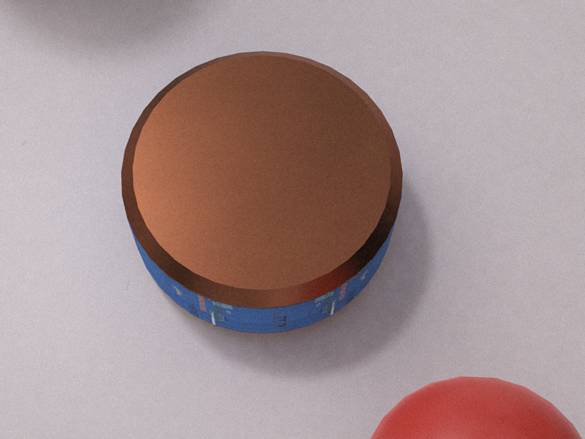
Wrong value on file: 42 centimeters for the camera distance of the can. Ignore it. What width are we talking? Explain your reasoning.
Distance from the camera ≈ 30.7 cm
Endpoints: (123, 157), (393, 225)
Apparent span = √((393 - 123)² + (225 - 157)²) = 278 px
Focal length ≈ 1030 px
True span = distance from the camera · apparent span / focal length = 30.7 · 278 / 1030 = 8.3 cm
